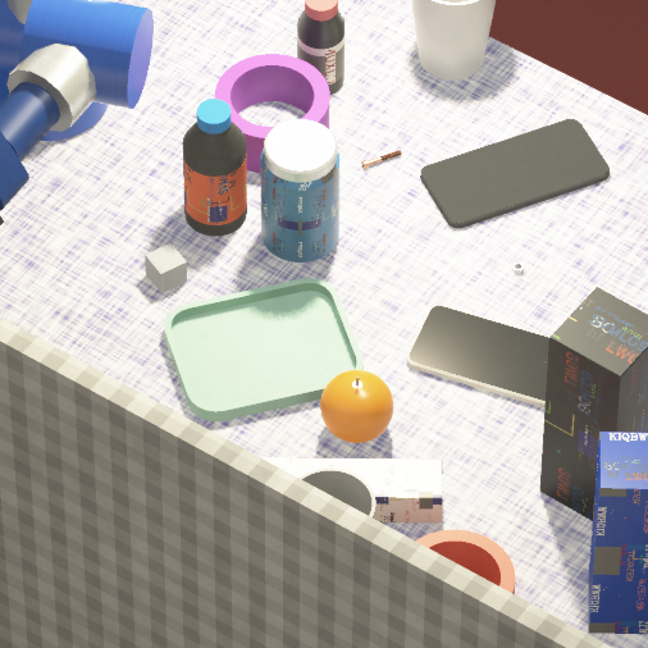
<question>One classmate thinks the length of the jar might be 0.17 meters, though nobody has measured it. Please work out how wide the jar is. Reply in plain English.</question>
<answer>roughly 0.07 meters</answer>
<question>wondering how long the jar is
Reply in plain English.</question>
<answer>around 0.13 meters</answer>
